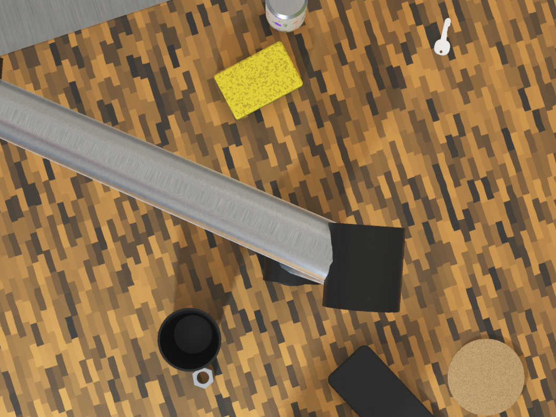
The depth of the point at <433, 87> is 1.88 m.
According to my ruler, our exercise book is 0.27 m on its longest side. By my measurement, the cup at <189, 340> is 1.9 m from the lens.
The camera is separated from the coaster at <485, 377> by 1.9 m.
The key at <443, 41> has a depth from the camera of 1.9 m.
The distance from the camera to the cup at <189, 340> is 1.9 m.
